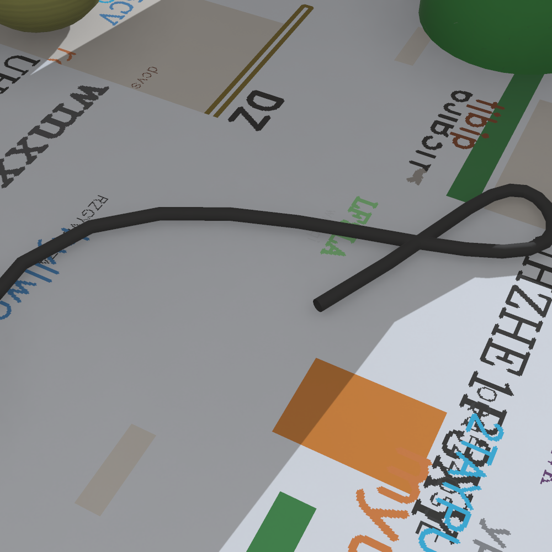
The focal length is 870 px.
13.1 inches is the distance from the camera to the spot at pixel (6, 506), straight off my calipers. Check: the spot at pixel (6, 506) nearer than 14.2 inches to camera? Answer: yes
